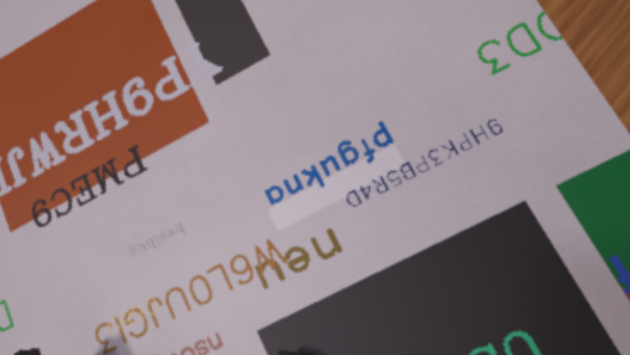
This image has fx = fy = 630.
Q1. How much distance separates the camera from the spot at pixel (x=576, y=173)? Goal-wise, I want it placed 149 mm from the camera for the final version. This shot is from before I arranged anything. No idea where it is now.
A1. 126 mm.

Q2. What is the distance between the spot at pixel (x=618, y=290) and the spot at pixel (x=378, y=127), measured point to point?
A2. 53 mm.

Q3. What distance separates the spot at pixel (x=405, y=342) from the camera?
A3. 122 mm.

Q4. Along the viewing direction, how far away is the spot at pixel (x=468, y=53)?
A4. 135 mm.

